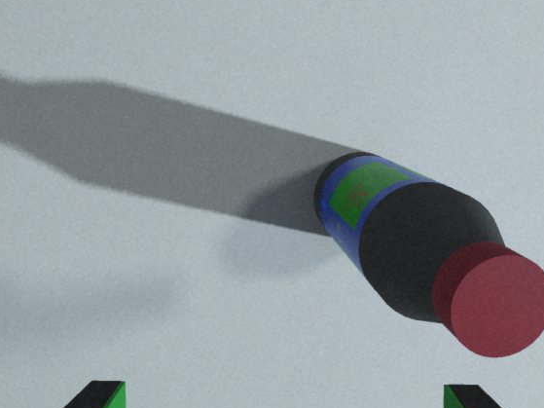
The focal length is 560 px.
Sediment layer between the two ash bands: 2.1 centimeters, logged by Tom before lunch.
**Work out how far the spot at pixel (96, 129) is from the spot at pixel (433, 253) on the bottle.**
Approximately 17.5 centimeters.

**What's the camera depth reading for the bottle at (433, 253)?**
Approximately 17.1 centimeters.

